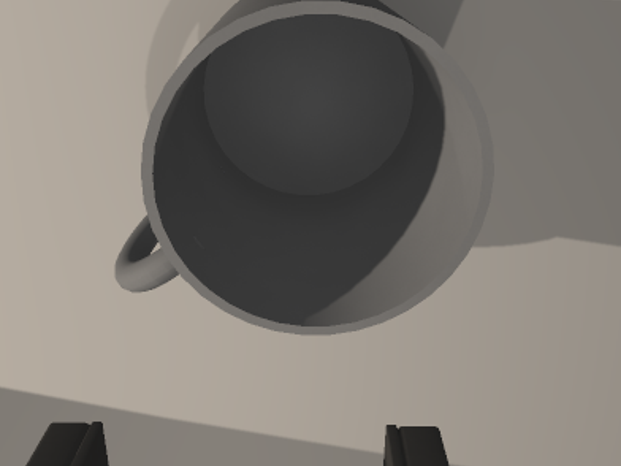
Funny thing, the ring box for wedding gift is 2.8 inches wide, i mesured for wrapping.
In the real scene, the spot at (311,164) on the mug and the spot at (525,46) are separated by 3.9 inches, point to point.
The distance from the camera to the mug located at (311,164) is 10.8 inches.
